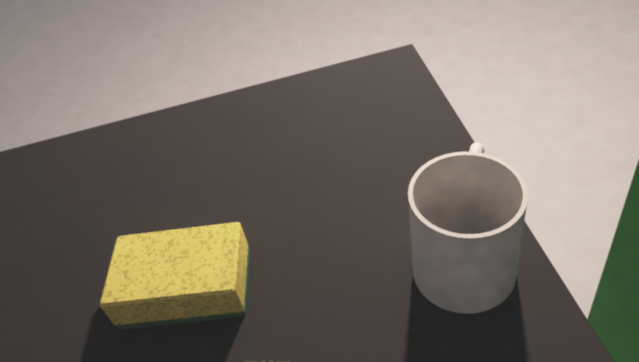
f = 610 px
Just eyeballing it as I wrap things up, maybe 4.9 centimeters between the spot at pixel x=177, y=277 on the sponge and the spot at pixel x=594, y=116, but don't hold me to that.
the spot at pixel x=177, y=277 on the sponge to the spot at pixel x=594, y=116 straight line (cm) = 156
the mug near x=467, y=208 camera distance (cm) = 46.2
